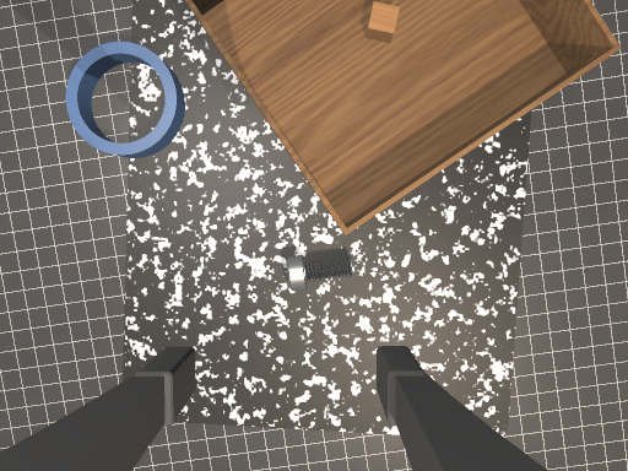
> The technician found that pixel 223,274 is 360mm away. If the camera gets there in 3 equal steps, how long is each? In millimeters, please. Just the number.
120
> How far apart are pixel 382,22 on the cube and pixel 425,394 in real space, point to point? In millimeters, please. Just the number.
300
